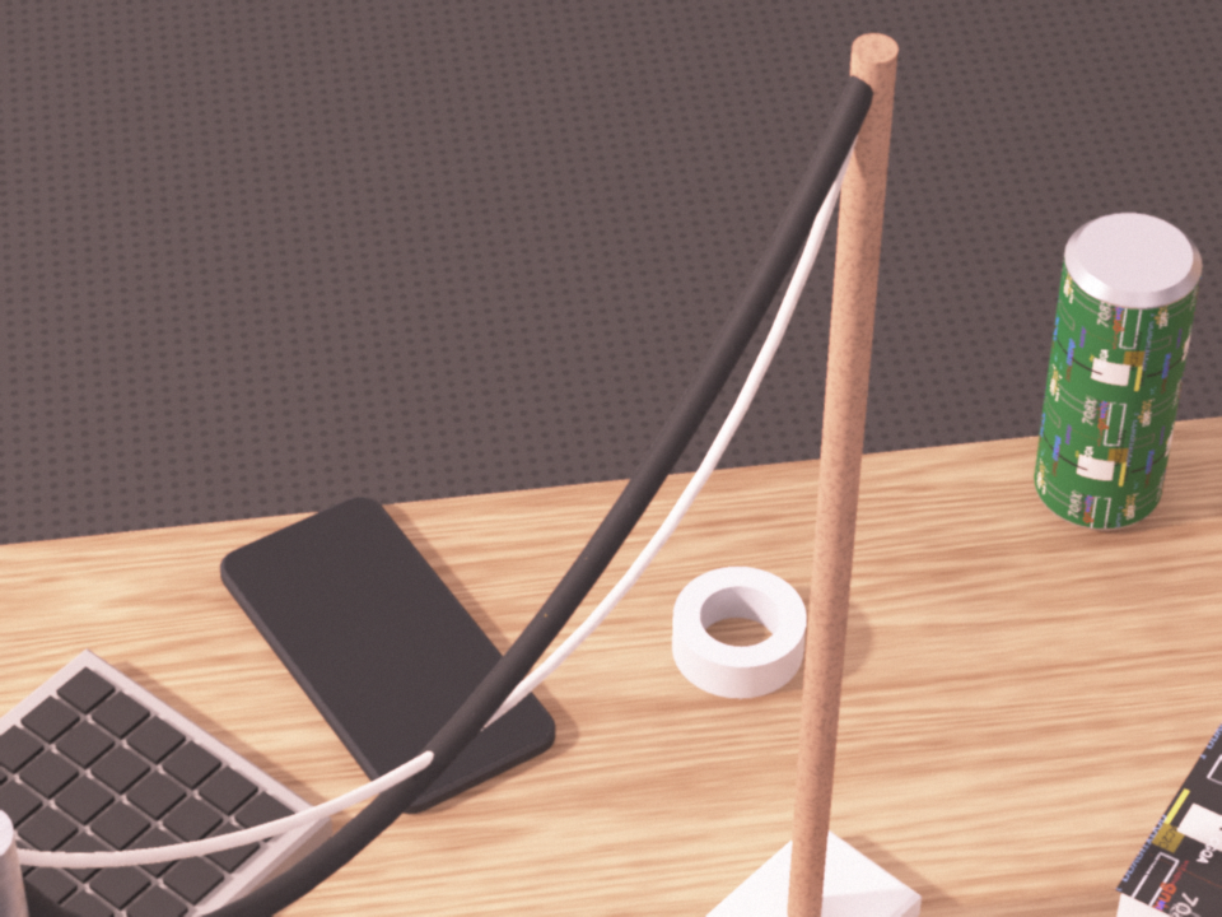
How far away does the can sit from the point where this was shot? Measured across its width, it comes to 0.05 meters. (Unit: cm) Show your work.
True span = 5.0 cm (given)
Opposite edges: (1049, 362), (1181, 381)
Span in the image = sqrt((1181 - 1049)**2 + (381 - 362)**2) = 133 px
Focal length ~ 3540 px
Depth = focal length * true span / span in the image = 3540 * 5.0 / 133 = 133.1 cm
